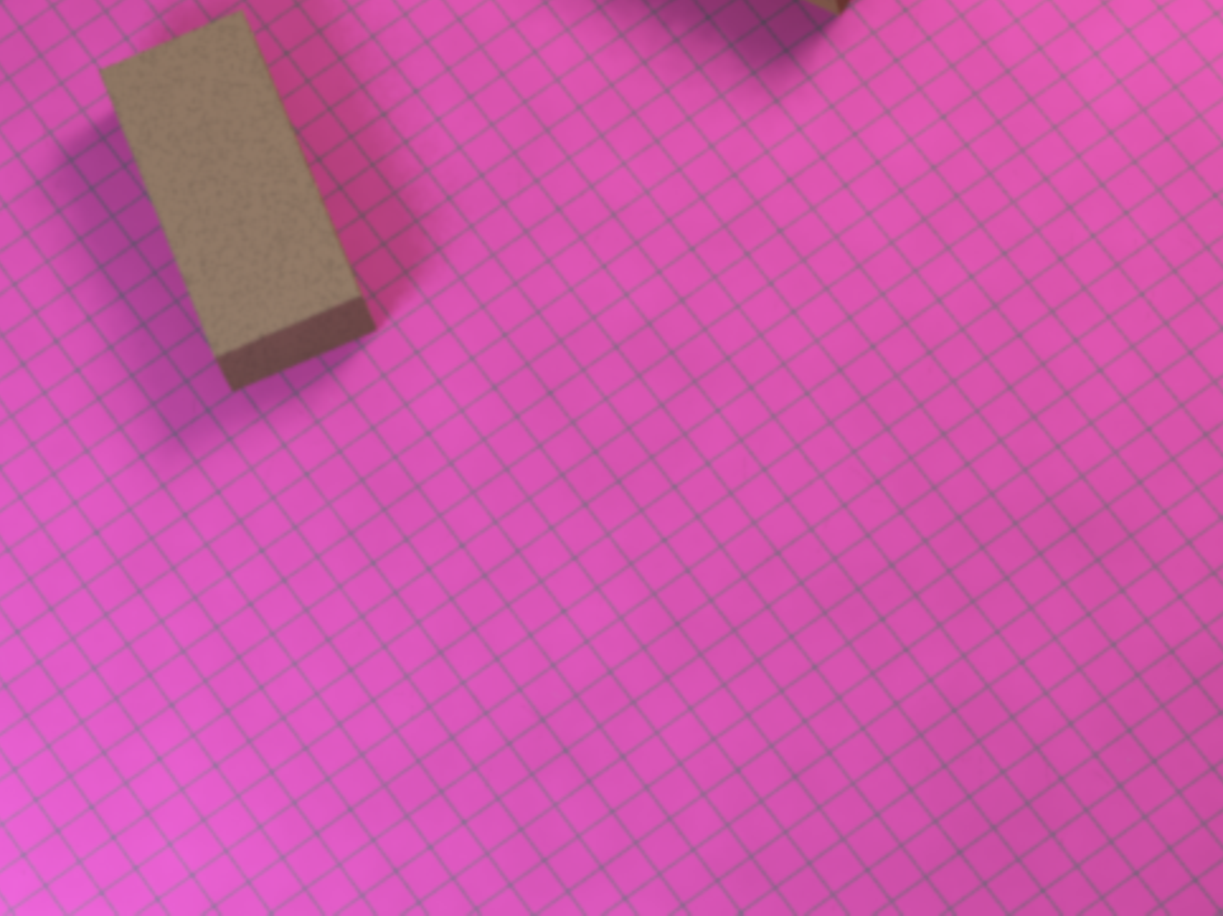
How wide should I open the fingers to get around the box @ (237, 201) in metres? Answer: around 0.07 metres
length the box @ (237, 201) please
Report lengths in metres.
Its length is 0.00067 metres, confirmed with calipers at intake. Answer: 0.00067 metres can't be right. It looks like about 0.17 metres.
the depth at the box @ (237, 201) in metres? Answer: around 3.45 metres
